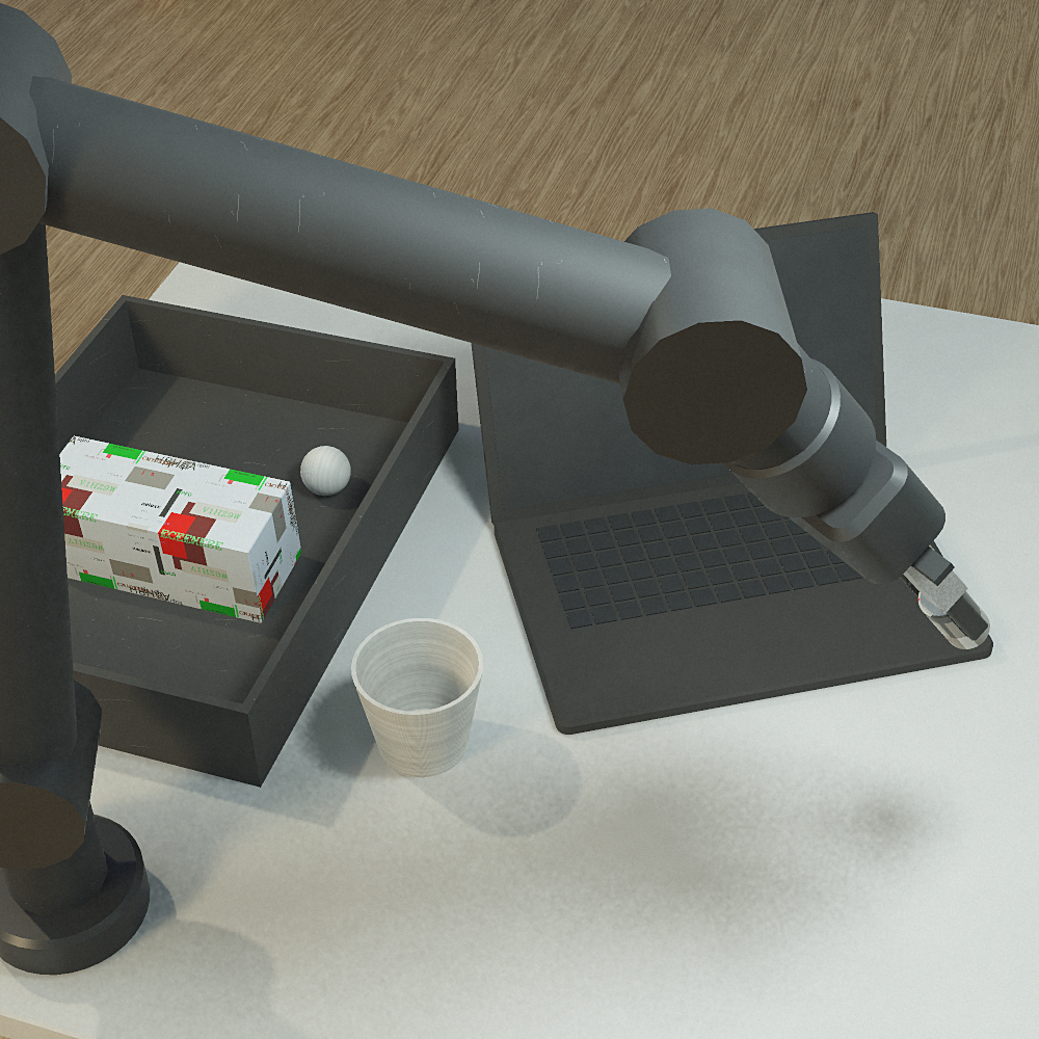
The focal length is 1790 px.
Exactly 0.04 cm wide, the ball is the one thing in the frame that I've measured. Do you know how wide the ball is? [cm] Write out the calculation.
0.04 cm can't be right, so I'll go by the picture.
Distance from the camera: about 141.3 cm
Opposite edges: (308, 453), (342, 487)
Size in pixels = sqrt((342 - 308)^2 + (487 - 453)^2) = 48 px
Actual size = distance from the camera * size in pixels / focal length = 141.3 * 48 / 1790 = 3.8 cm
